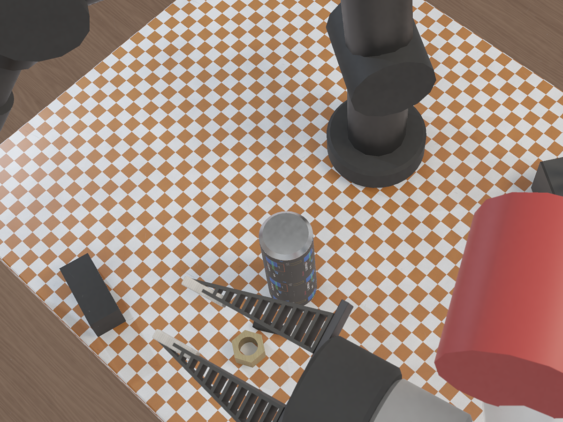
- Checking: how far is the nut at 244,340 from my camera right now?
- I'd estimate 99.7 cm.
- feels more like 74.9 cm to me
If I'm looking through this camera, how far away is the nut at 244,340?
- I'd say 99.7 cm.
